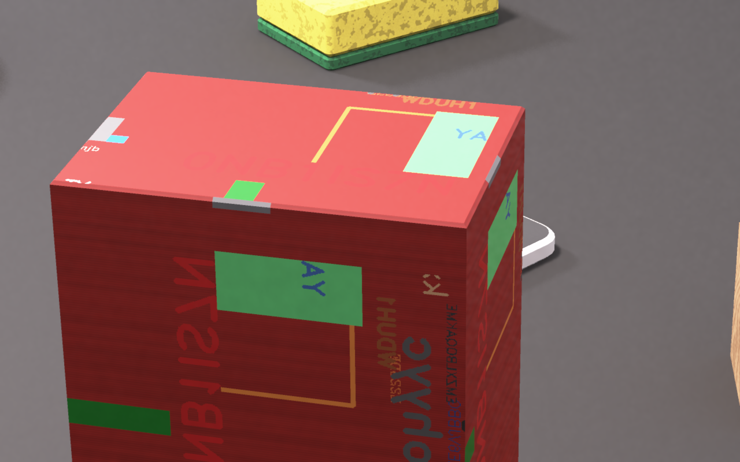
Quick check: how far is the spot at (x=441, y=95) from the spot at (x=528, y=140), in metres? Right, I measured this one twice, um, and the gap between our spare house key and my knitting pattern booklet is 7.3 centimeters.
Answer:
0.057
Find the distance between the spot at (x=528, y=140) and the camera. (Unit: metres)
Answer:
0.947
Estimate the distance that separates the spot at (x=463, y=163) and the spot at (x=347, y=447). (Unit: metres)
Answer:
0.069
